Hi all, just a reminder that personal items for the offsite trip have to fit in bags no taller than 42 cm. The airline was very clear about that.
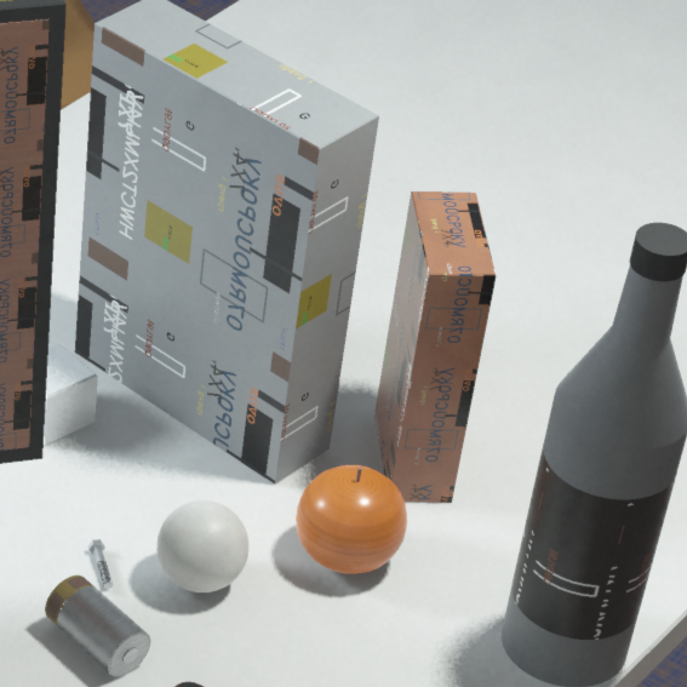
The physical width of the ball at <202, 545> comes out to 6 cm.
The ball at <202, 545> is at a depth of 155 cm.
